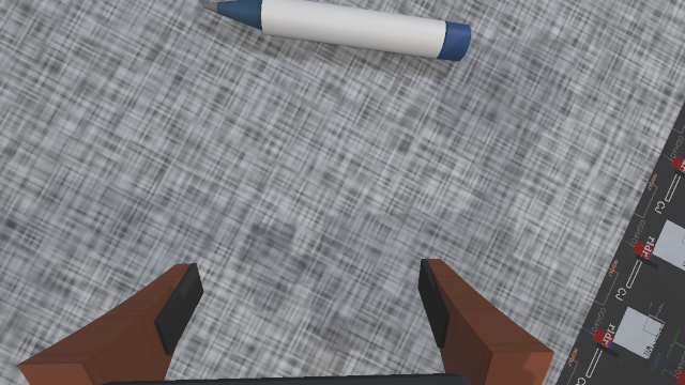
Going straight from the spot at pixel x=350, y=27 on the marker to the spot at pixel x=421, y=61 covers 4 centimeters.
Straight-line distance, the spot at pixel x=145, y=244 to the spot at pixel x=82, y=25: 11 centimeters.
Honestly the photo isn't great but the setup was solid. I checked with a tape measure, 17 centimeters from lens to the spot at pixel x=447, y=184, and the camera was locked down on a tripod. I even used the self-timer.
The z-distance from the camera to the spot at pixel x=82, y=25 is 16 centimeters.
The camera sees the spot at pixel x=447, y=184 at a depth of 17 centimeters.
